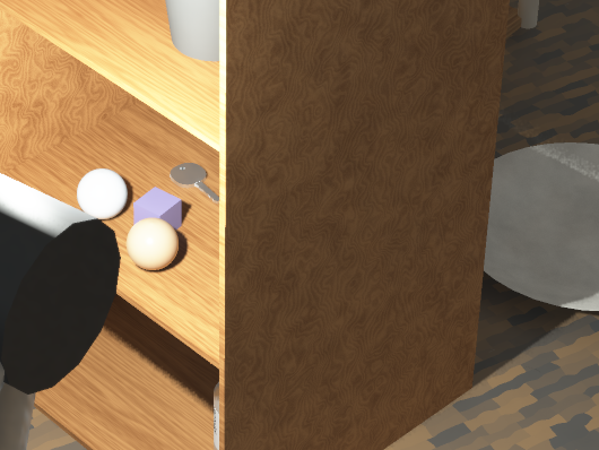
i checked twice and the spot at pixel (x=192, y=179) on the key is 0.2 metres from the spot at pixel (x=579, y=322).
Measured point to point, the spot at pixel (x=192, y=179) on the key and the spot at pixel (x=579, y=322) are 0.2 metres apart.
